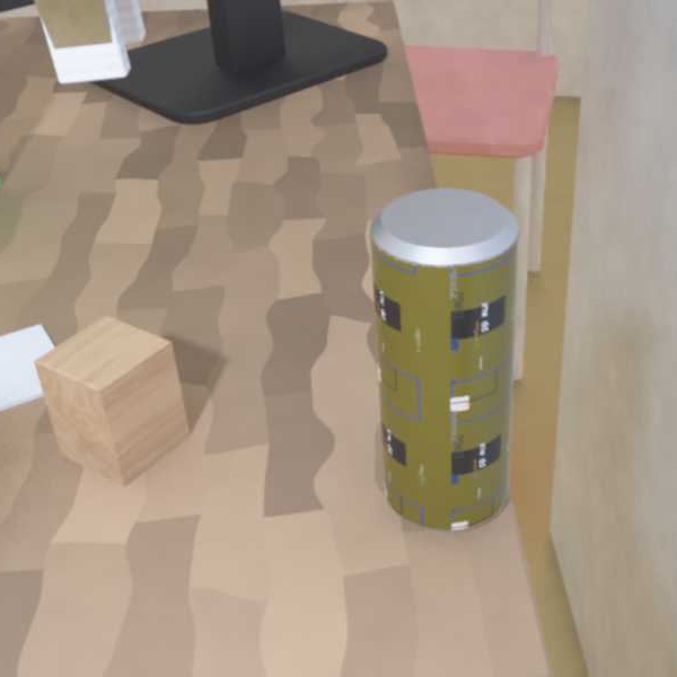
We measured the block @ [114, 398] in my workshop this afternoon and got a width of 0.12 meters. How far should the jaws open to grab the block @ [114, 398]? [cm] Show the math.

Actual span = 12.0 cm (your figure)
Answer: 12.0 cm
